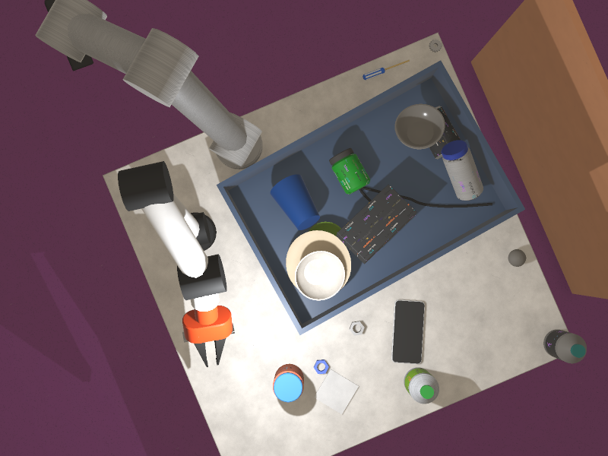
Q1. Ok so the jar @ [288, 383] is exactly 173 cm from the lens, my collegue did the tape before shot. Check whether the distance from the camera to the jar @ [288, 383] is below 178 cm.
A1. yes

